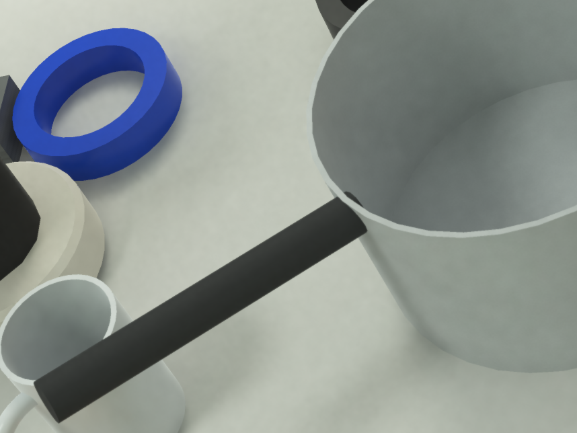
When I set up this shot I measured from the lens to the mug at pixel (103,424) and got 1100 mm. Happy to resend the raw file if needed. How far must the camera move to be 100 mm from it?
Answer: 1000 mm
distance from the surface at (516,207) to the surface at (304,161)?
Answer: about 178 mm
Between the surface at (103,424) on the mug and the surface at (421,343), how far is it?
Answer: about 208 mm
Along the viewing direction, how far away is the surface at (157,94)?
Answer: about 1317 mm
